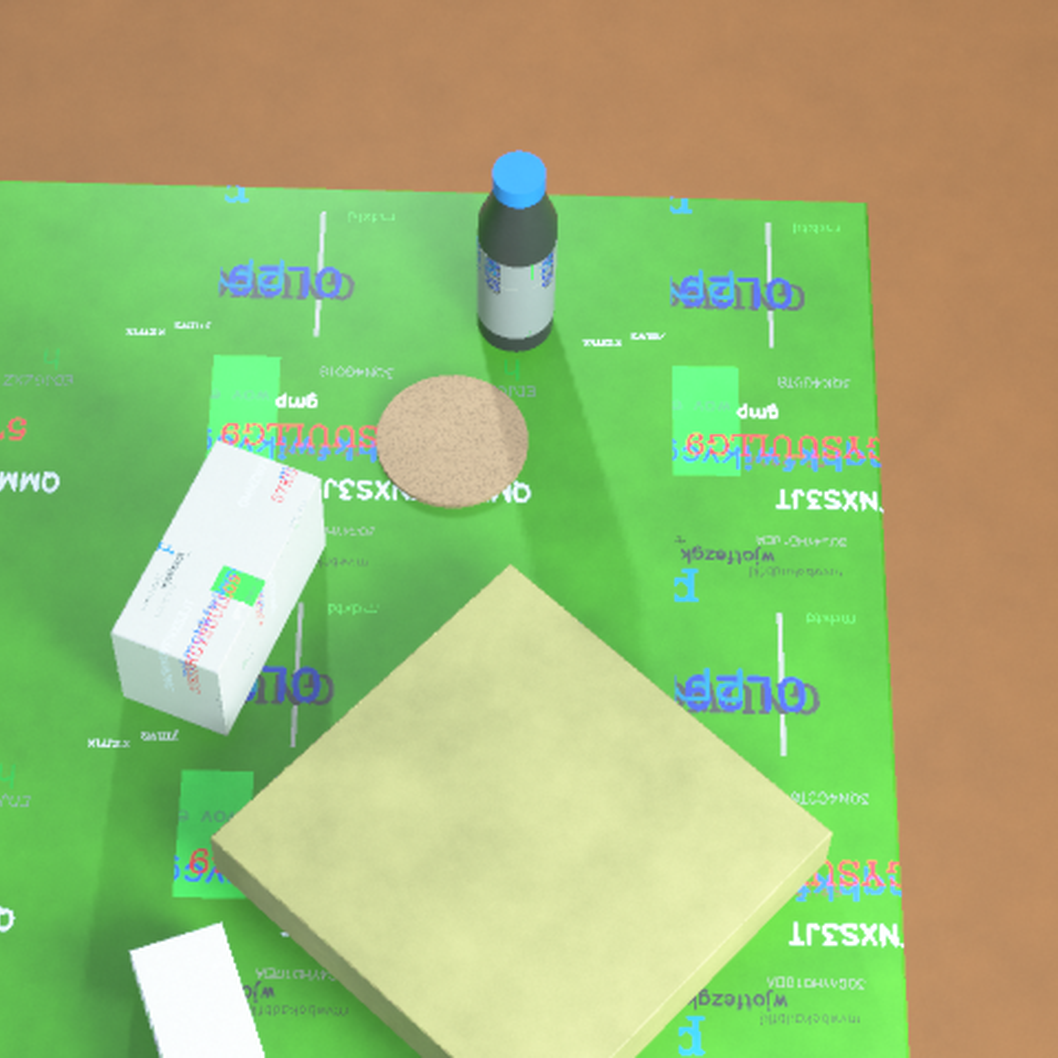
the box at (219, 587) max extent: 0.15 m
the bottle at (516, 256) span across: 0.04 m
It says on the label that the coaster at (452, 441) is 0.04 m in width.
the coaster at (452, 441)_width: 0.04 m
